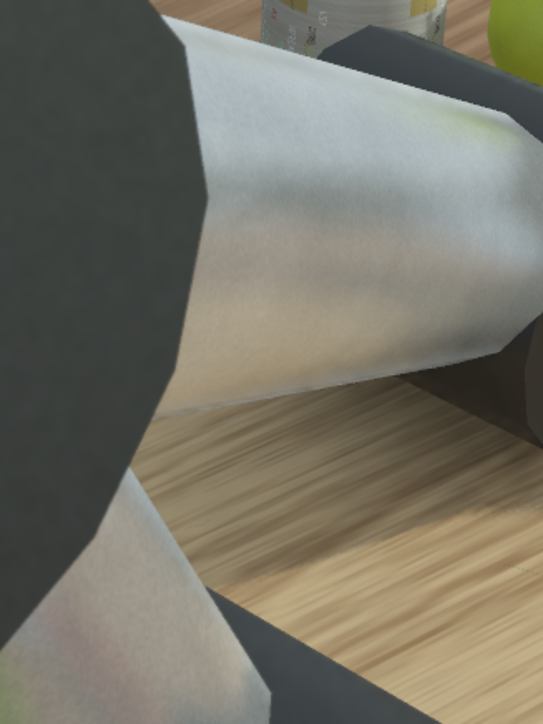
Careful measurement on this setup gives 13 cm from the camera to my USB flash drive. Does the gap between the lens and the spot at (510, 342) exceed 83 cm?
no
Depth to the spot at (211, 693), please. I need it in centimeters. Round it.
approximately 38 cm
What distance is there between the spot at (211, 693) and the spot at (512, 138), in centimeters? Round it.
approximately 33 cm
